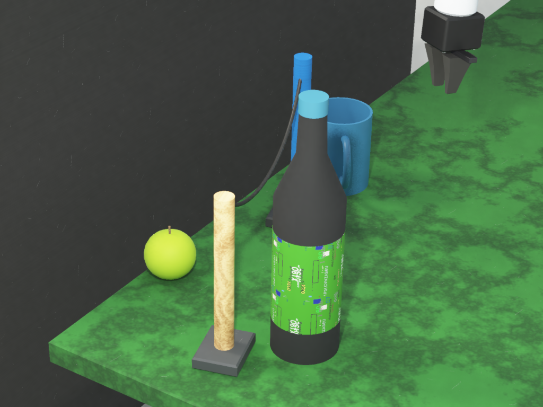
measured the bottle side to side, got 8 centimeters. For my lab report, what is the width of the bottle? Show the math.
Actual span = 8.0 cm (from the question)
There's nothing to calculate: the width is 8.0 cm.
